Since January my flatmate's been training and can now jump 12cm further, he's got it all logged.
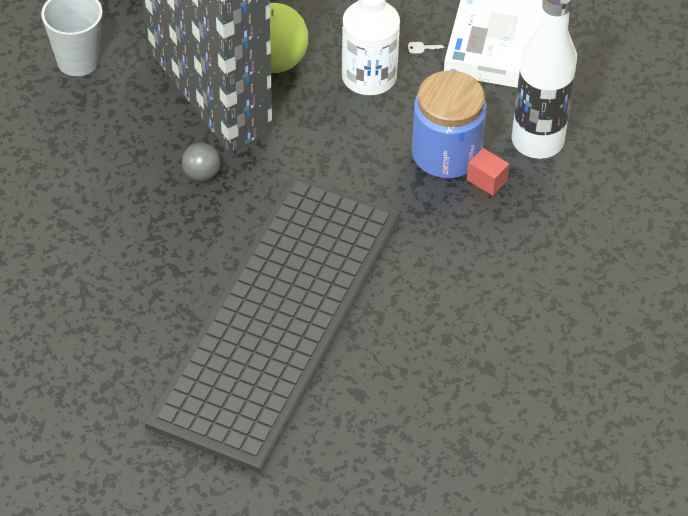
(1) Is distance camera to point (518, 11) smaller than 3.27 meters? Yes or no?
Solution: yes
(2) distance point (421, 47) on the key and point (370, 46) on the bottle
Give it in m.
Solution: about 0.12 meters
